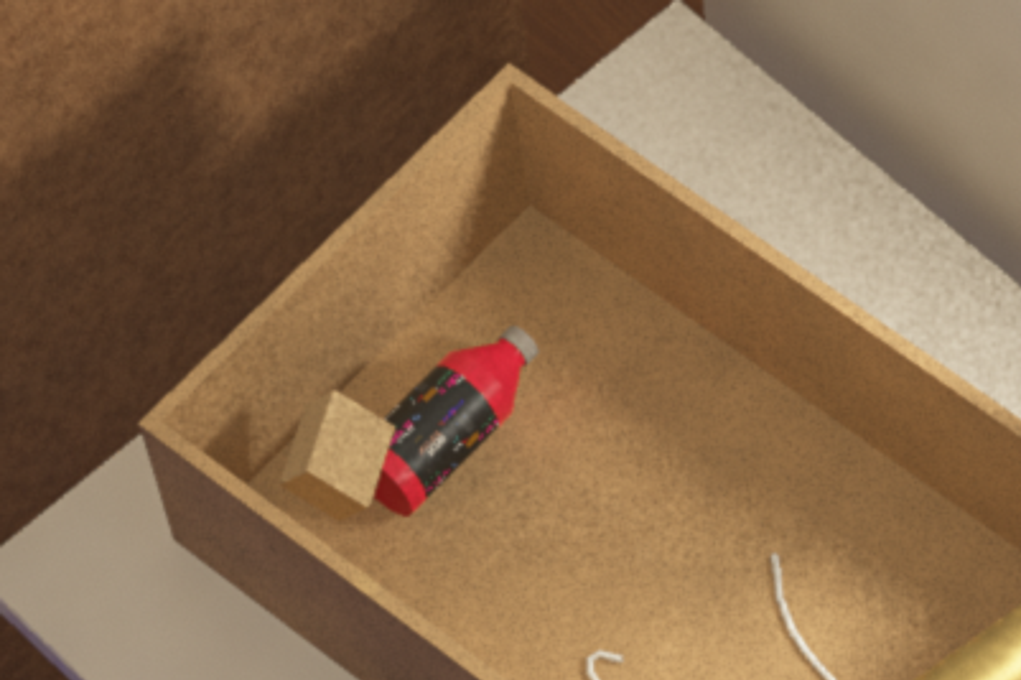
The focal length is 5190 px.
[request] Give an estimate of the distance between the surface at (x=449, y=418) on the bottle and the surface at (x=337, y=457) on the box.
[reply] 0.11 metres
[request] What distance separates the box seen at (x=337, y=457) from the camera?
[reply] 3.76 metres
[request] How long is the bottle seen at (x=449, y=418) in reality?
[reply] 0.16 metres
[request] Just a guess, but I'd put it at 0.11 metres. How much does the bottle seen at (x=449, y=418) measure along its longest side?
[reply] 0.16 metres
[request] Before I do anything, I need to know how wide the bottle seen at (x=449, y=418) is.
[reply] 0.06 metres
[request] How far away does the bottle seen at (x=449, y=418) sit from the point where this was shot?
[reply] 3.84 metres
